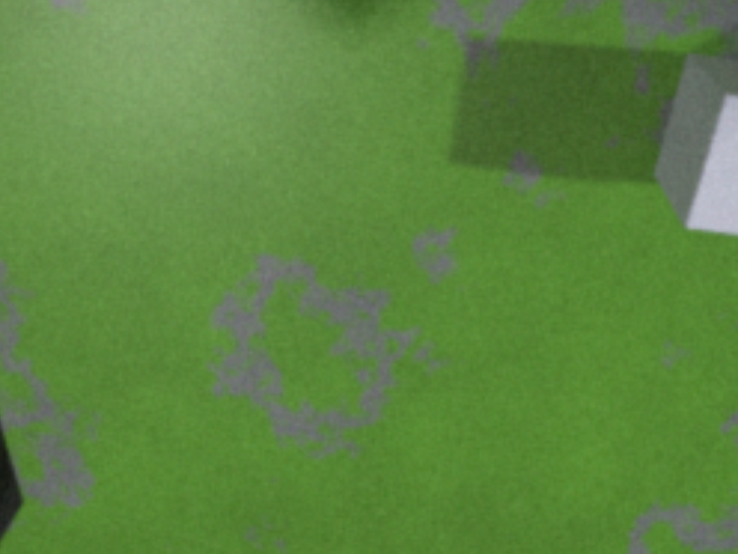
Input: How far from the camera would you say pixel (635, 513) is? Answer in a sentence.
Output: Pixel (635, 513) is at a depth of 0.26 metres.
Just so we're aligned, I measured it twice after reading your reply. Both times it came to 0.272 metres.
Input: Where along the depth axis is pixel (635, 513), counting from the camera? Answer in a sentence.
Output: Pixel (635, 513) sits 0.272 metres from the camera.
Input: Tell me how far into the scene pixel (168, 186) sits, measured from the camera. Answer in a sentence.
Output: In camera coordinates, pixel (168, 186) has a depth of 0.226 metres.
